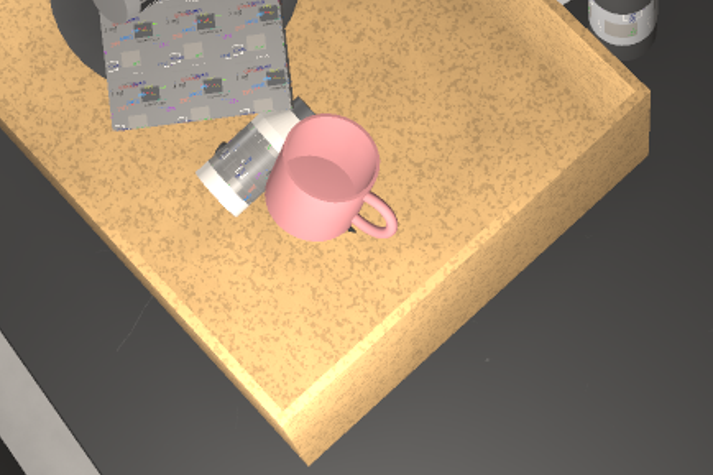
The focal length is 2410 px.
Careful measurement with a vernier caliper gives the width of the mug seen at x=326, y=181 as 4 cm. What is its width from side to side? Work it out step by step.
Real size = 4.0 cm, as given
Answer: 4.0 cm
